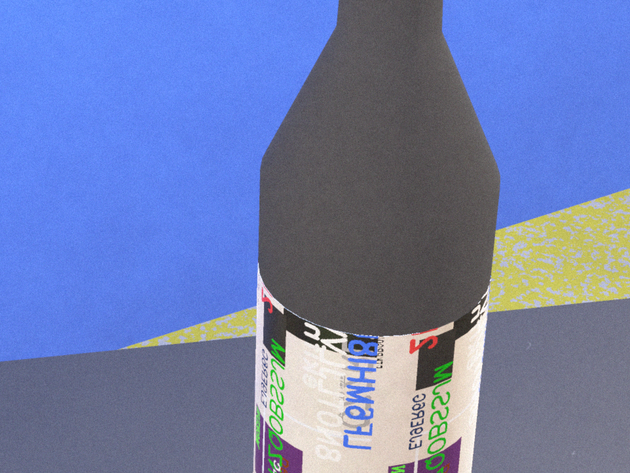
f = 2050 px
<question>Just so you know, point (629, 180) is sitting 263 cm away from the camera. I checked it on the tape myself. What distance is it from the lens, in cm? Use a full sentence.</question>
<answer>Along the camera's viewing axis, point (629, 180) is 263 cm out.</answer>
